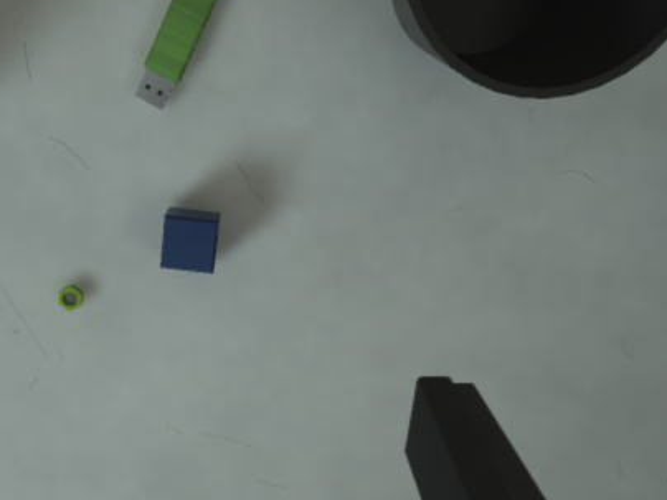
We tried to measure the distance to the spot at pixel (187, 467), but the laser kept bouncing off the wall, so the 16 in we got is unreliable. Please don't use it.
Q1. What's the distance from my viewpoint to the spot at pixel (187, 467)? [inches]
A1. 12.2

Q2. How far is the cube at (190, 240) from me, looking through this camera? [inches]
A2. 10.4

